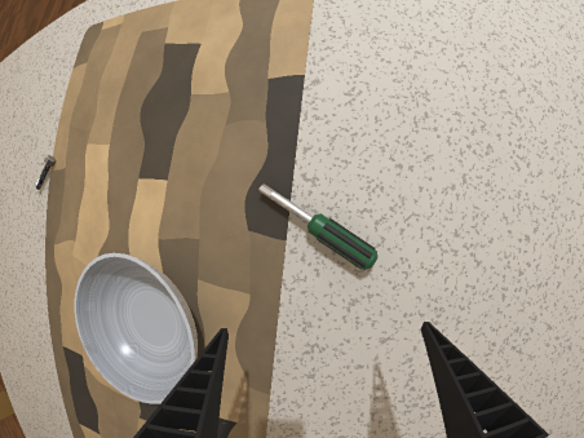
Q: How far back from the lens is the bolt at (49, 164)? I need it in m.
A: approximately 0.266 metres
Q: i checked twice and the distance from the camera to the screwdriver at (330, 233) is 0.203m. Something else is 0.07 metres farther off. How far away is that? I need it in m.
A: 0.273 metres
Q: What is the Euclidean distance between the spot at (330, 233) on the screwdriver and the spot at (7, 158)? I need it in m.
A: approximately 0.47 metres
